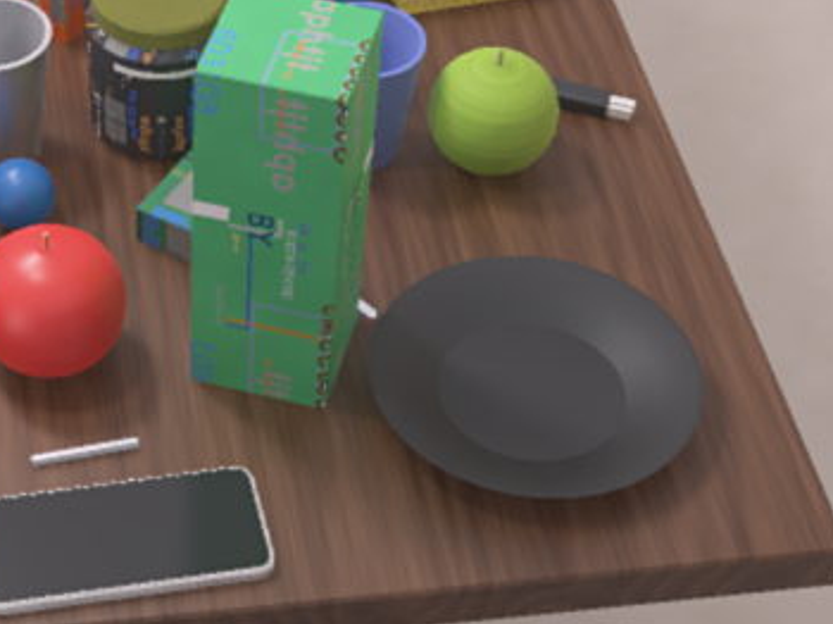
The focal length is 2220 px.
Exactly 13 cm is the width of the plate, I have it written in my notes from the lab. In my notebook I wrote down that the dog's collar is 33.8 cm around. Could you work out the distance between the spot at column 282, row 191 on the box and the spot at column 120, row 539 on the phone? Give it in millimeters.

Around 141 mm

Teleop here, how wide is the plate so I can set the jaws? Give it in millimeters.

130 mm

